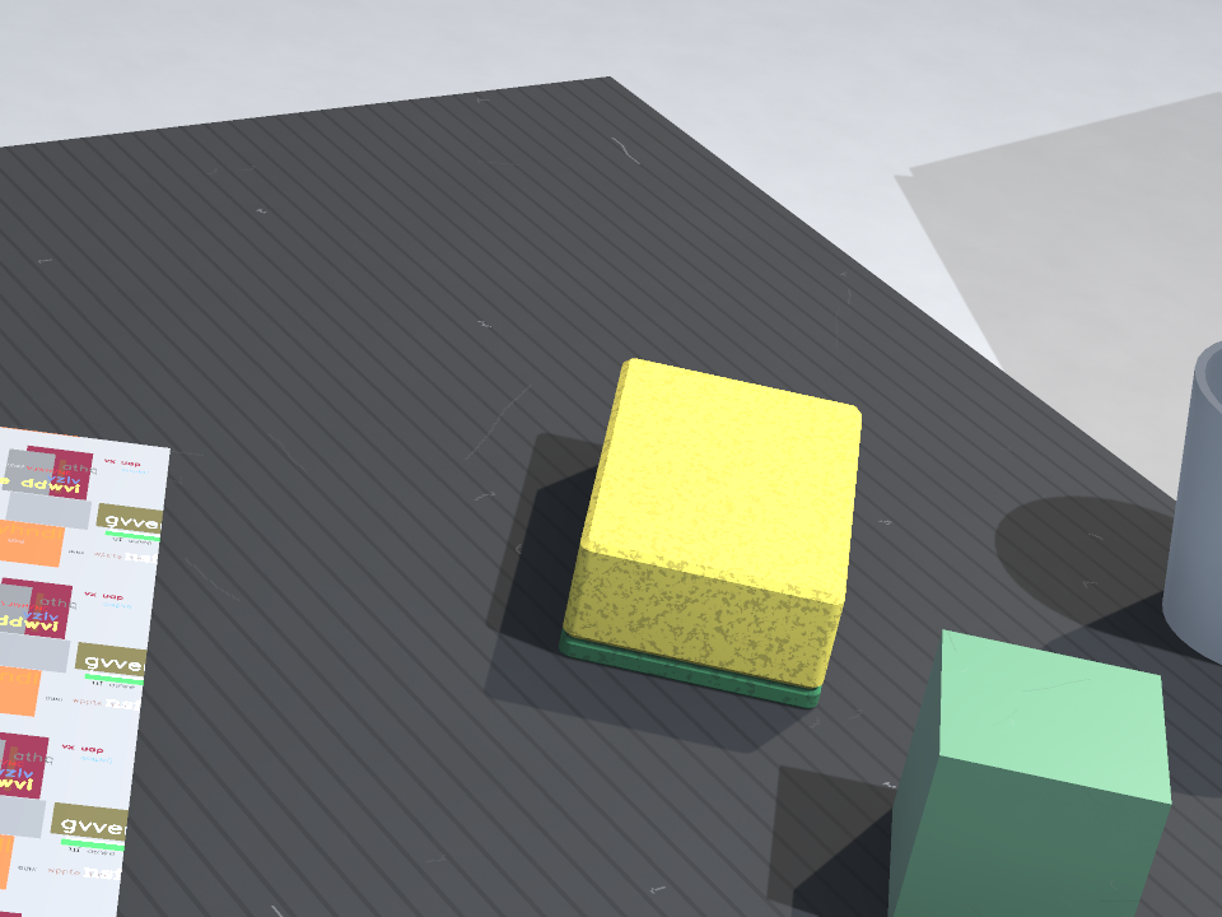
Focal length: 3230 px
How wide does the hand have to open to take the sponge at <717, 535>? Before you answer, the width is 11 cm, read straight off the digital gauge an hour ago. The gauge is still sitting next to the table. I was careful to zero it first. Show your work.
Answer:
Real size = 11.0 cm, as given
There's nothing to calculate: the width is 11.0 cm.
